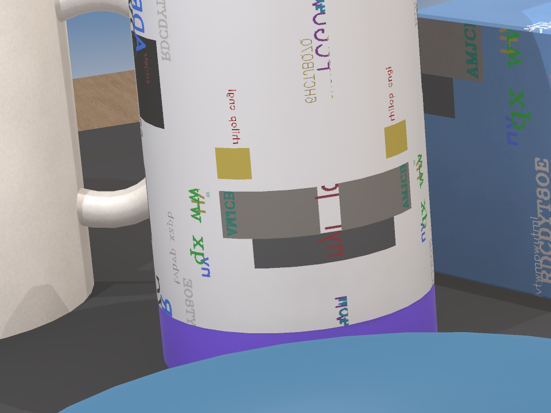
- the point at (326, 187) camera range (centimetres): 54.5
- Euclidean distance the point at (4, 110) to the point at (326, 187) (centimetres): 10
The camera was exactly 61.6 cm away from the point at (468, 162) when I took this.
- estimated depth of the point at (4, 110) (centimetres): 60.1
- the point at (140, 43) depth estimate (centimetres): 55.5
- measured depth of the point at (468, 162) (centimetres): 61.6
